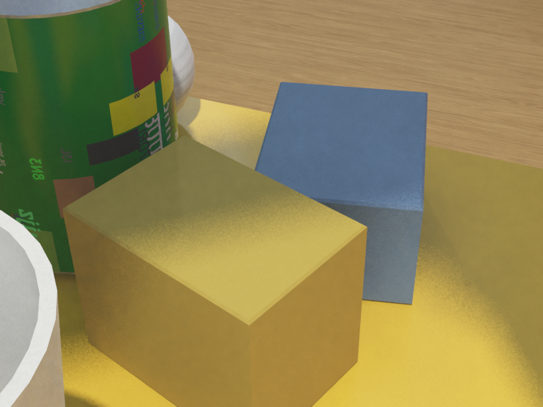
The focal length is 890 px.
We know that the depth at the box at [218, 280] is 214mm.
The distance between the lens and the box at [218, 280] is 214mm.
